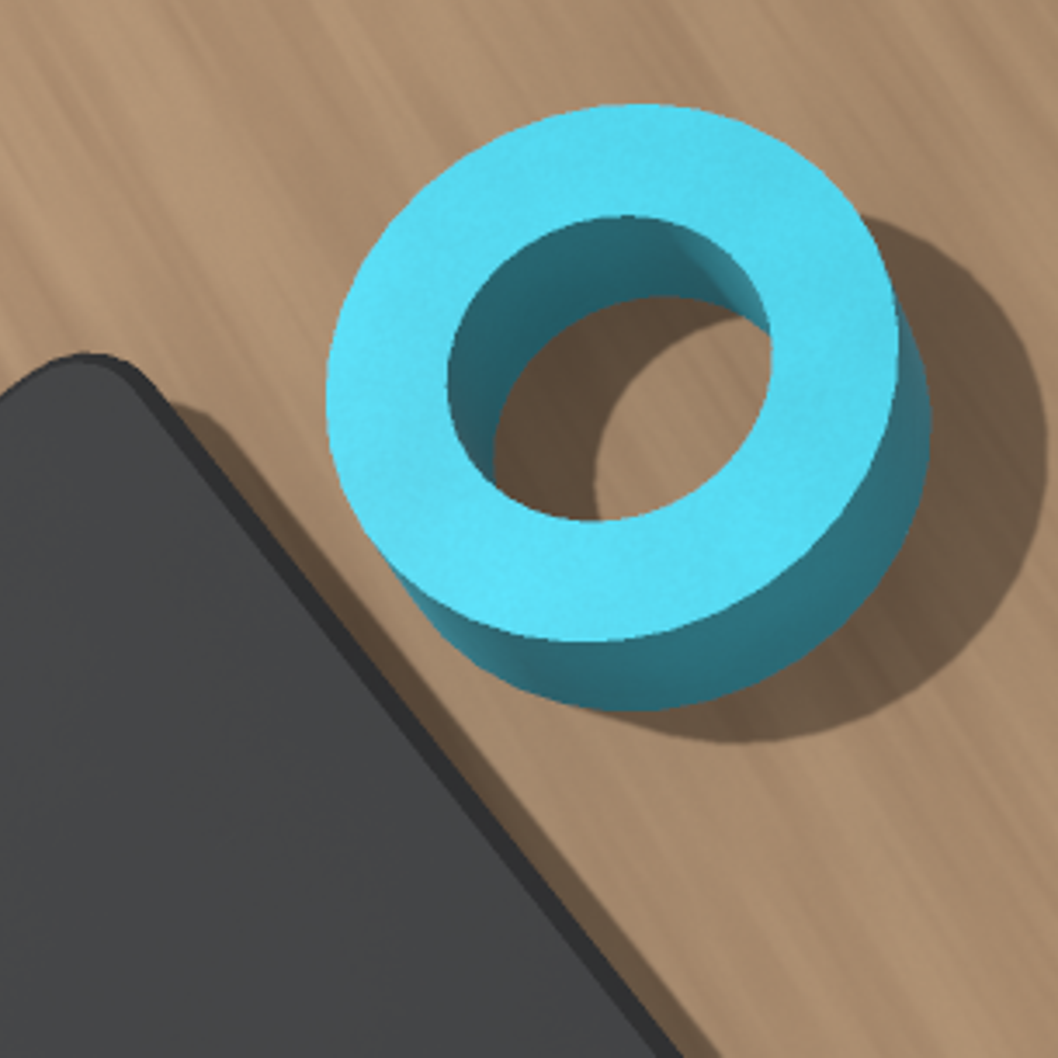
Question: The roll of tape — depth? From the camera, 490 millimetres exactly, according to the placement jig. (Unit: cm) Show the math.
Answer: Distance ≈ 49.0 cm, as given
No estimate is needed, so the answer is 49.0 cm.
